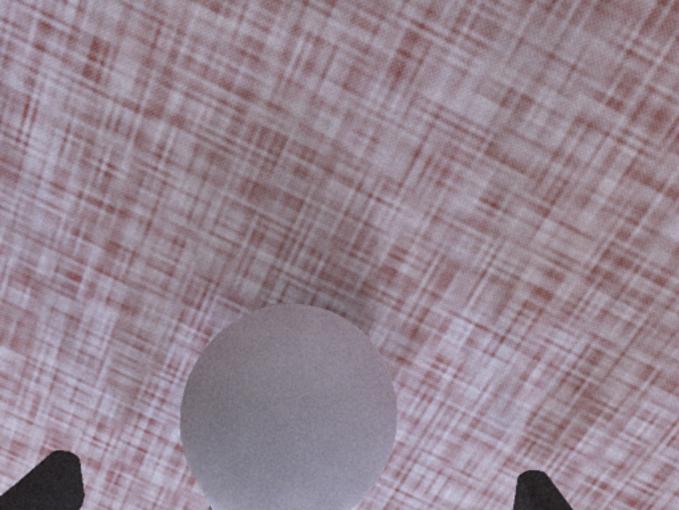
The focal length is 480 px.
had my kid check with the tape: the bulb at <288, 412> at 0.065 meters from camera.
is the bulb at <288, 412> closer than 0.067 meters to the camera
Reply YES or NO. YES
